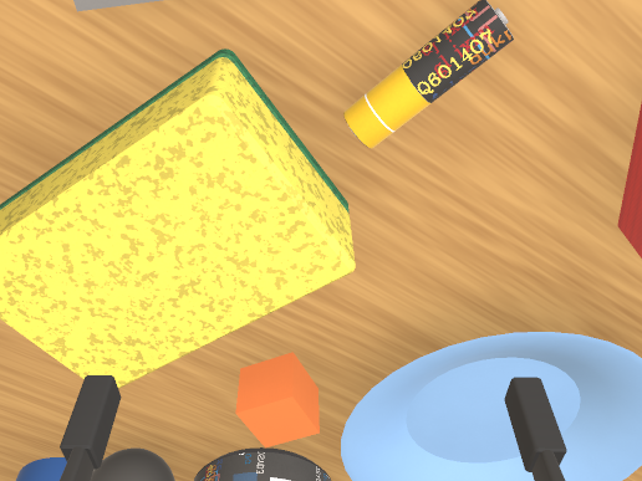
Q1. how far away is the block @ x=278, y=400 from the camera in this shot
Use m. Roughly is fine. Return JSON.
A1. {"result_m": 0.23}

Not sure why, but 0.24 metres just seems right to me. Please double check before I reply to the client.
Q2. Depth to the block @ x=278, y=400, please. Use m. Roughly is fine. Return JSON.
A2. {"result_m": 0.23}

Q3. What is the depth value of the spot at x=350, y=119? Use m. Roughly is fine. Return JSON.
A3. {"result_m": 0.17}

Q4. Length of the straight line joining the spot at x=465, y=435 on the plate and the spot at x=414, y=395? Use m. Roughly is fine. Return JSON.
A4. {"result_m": 0.04}

